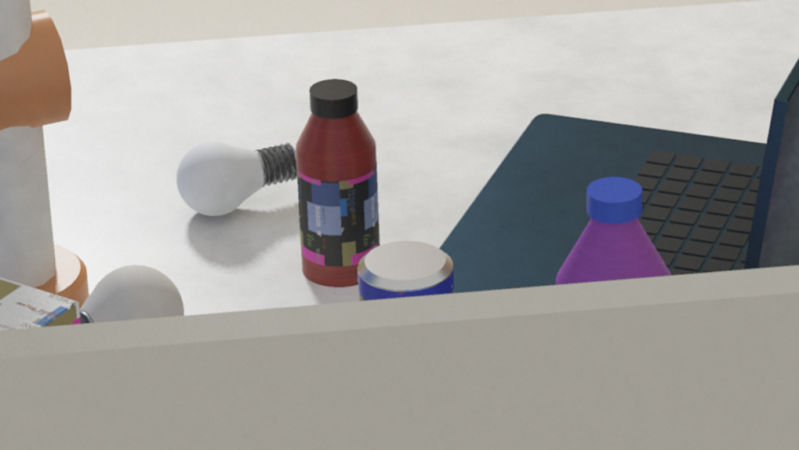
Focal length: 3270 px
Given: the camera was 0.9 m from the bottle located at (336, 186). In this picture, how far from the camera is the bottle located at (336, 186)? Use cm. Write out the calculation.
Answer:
Depth = 90.0 cm (given)
So the depth is 90.0 cm.
